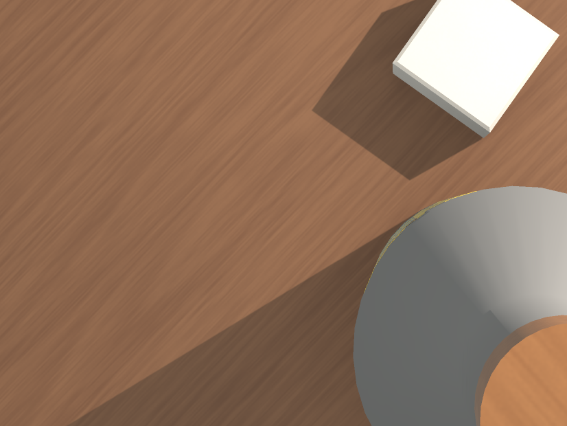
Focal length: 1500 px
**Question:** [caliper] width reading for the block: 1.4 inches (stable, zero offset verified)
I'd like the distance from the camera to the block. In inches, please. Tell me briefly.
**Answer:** The camera is 17.6 inches from the block.

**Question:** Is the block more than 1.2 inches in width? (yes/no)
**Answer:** yes

